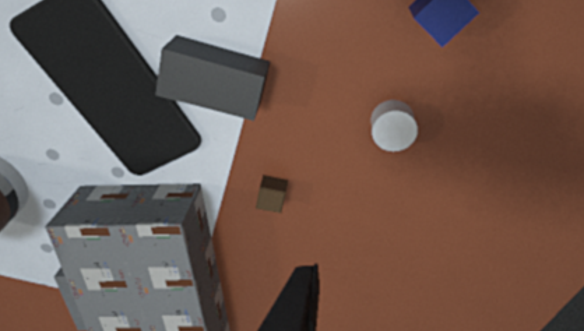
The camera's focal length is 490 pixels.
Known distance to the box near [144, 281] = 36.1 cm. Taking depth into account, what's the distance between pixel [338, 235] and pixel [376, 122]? 11.3 cm.
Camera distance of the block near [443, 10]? 26.6 cm.
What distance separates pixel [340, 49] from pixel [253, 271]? 20.3 cm.
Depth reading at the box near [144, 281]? 36.1 cm.
